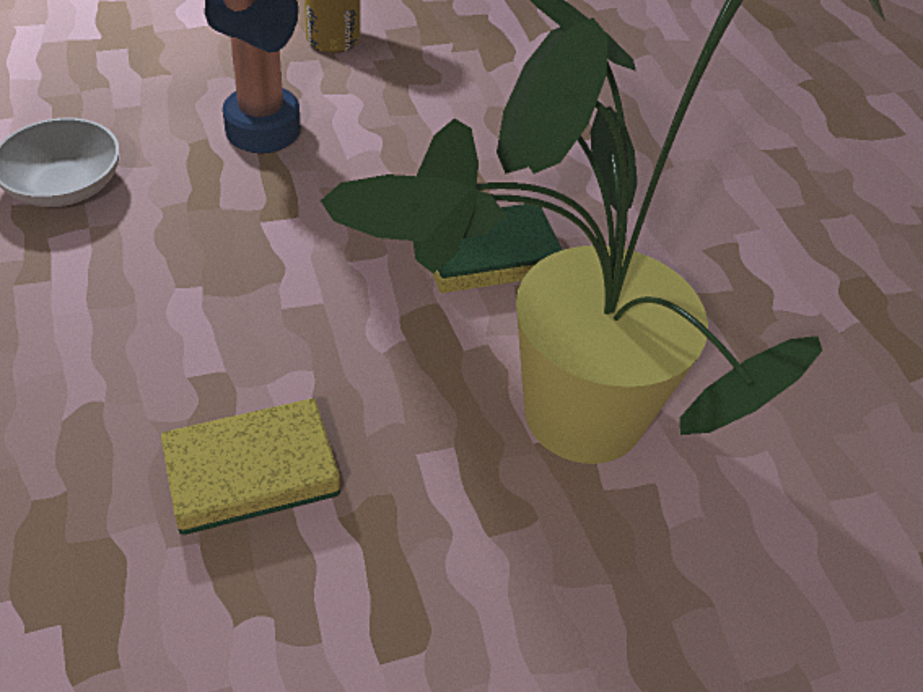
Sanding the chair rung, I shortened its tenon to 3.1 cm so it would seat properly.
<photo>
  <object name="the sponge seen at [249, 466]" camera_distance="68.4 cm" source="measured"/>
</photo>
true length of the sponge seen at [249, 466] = 11.3 cm
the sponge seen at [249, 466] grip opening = 7.6 cm
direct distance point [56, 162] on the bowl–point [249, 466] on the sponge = 41.8 cm
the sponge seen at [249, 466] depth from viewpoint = 68.4 cm
